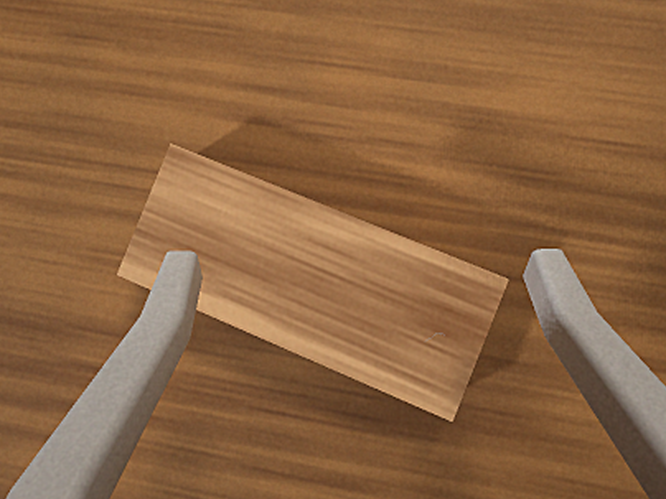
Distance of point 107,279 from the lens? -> Point 107,279 is at a depth of 20.5 cm.
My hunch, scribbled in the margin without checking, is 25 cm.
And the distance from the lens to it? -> The depth at point 107,279 is 20.5 cm.
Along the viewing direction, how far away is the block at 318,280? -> In camera coordinates, the block at 318,280 has a depth of 17.3 cm.
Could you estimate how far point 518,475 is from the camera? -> Measured from the camera, point 518,475 is 19.3 cm away.
